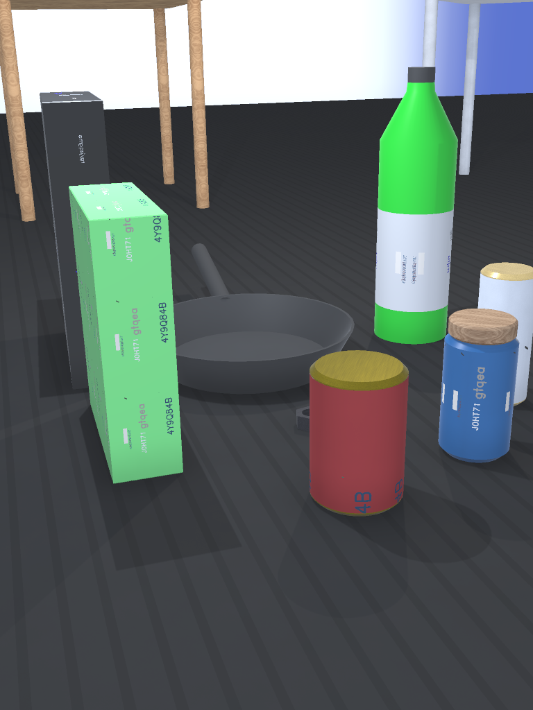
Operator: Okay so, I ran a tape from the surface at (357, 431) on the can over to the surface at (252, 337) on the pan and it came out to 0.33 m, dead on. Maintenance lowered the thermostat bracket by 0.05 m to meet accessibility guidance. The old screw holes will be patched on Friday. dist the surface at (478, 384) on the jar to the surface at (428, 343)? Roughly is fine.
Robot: roughly 0.25 m
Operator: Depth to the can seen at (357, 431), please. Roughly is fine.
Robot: roughly 0.46 m
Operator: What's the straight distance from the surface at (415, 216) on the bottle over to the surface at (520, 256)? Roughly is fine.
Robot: roughly 0.4 m
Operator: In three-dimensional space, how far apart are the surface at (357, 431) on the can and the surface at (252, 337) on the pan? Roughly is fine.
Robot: 0.33 m
